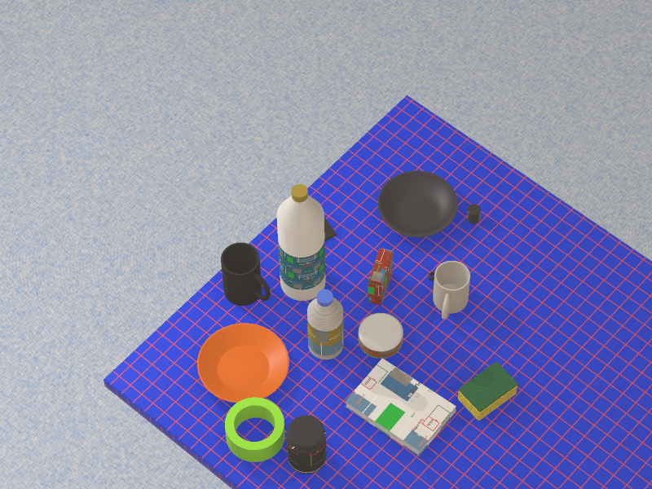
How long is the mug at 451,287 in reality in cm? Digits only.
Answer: 10
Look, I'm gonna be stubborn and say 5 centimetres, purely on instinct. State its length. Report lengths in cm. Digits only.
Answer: 10
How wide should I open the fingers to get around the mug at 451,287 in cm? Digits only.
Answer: 6
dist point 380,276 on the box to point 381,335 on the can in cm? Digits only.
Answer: 11
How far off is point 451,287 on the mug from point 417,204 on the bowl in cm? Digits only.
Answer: 20
